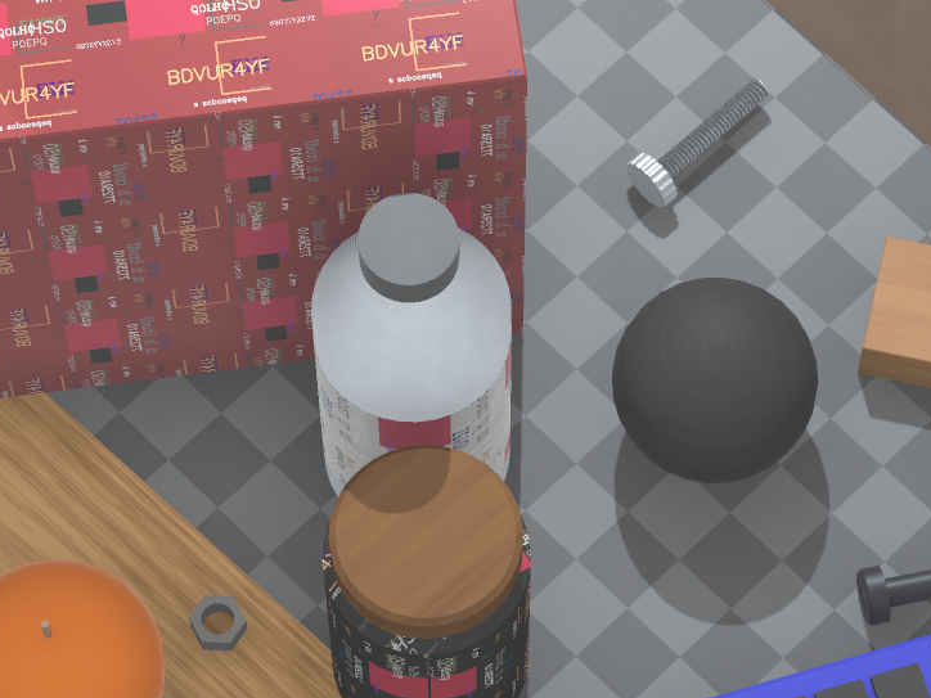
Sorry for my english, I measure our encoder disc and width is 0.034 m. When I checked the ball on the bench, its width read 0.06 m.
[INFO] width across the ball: 0.06 m
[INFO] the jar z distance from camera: 1.25 m
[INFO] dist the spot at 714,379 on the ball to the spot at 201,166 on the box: 0.17 m
